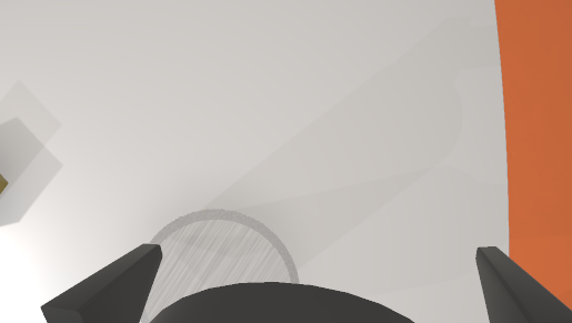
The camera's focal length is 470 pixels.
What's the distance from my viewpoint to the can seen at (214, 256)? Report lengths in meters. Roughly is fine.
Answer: 0.18
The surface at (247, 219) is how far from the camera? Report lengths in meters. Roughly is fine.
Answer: 0.18
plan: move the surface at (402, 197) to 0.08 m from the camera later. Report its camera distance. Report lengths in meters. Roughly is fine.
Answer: 0.32
